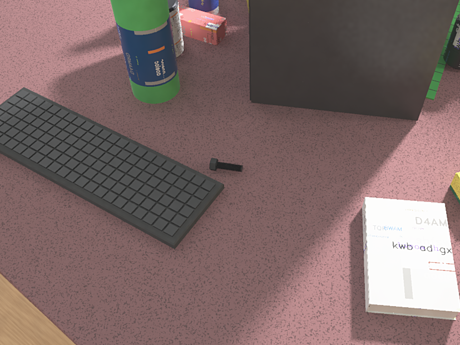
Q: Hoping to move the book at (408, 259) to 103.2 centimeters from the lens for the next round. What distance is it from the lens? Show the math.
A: Actual size ~ 12.4 cm
Endpoints: (363, 260), (452, 257)
Size in pixels = sqrt((452 - 363)**2 + (260 - 257)**2) = 89 px
Focal length ~ 520 px
Depth = focal length * actual size / size in pixels = 520 * 12.4 / 89 = 72.4 cm
